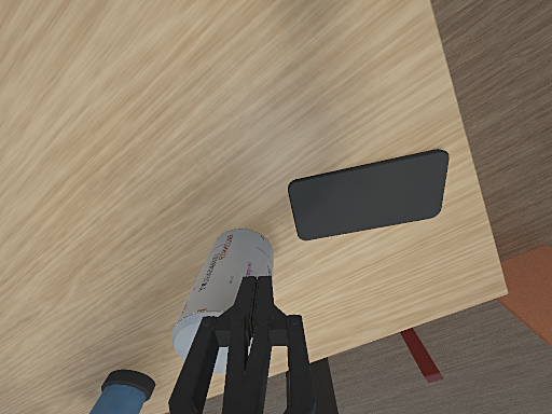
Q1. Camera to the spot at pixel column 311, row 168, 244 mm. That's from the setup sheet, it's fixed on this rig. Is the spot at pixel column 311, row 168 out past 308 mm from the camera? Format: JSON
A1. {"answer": false}

